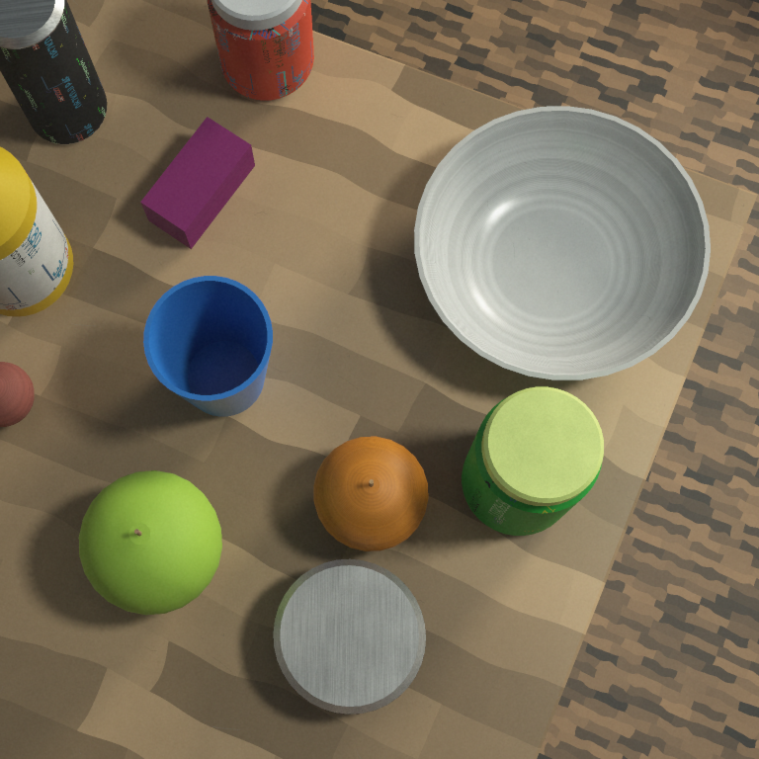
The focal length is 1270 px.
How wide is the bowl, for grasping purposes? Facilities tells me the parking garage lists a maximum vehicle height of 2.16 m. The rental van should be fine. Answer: 0.17 m, roughly.
